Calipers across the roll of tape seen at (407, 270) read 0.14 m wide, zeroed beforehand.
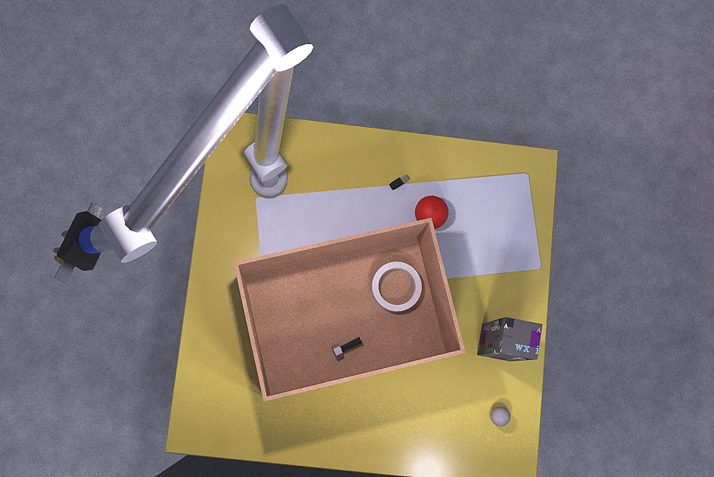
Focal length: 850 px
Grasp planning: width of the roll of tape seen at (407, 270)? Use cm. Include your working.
True span ≈ 14.0 cm (from the question)
So the width is 14.0 cm.
